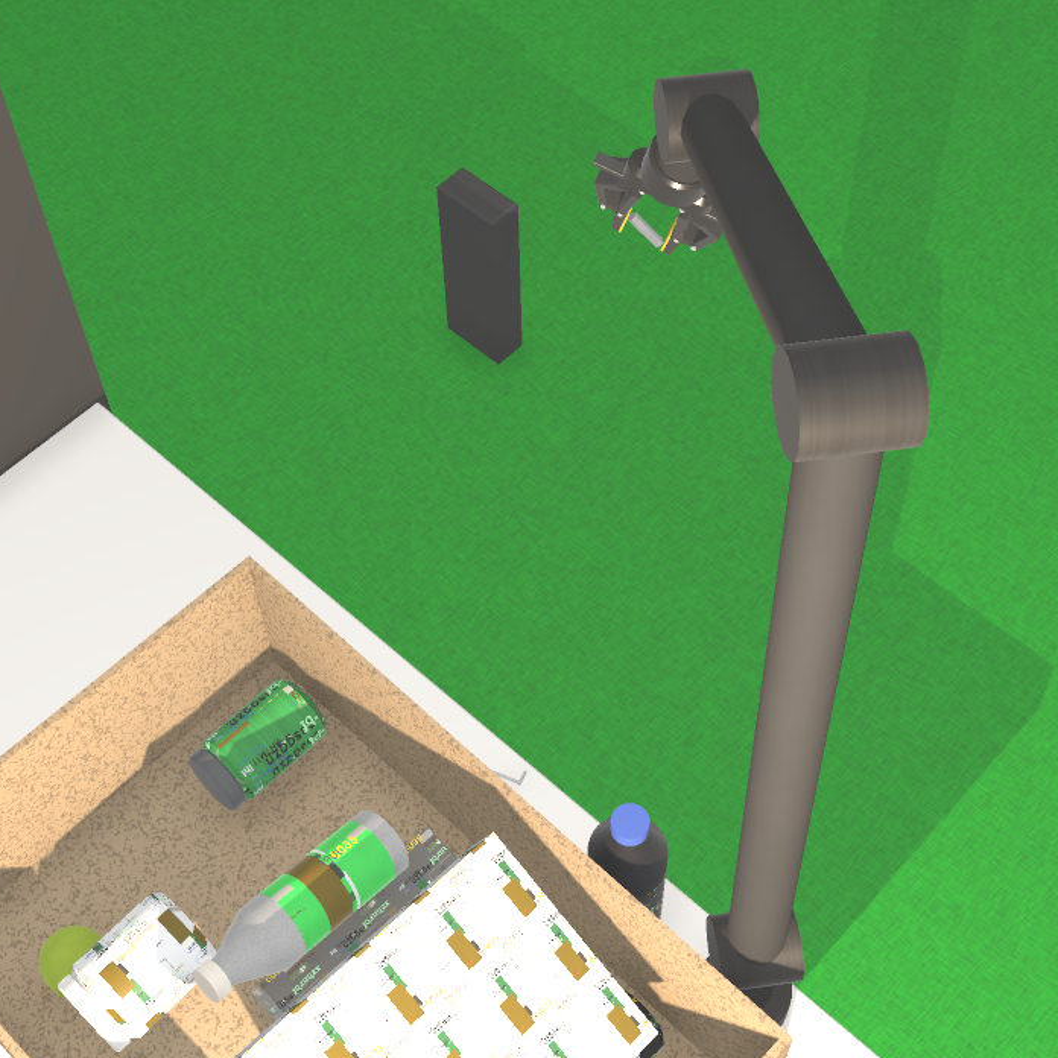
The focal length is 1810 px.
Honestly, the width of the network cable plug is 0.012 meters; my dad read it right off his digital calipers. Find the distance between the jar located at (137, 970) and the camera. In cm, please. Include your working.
True size ≈ 7.5 cm
Opposite edges: (106, 935), (171, 1005)
Apparent size = √((171 − 106)² + (1005 − 935)²) = 96 px
Distance = focal length × true size ÷ apparent size = 1810 × 7.5 ÷ 96 = 141.4 cm
